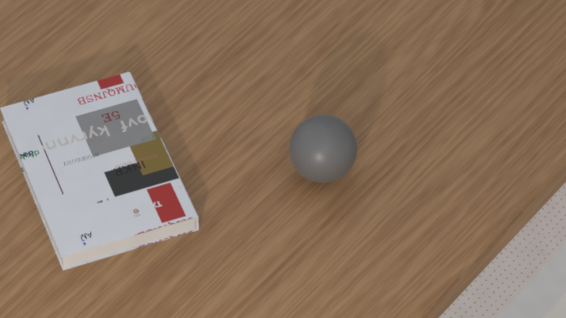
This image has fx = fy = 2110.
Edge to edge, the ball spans 0.06 meters.
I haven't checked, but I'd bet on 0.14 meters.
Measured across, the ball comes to 0.06 meters.
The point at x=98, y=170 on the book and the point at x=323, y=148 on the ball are 0.2 meters apart.
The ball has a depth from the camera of 1.87 meters.
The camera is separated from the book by 1.91 meters.
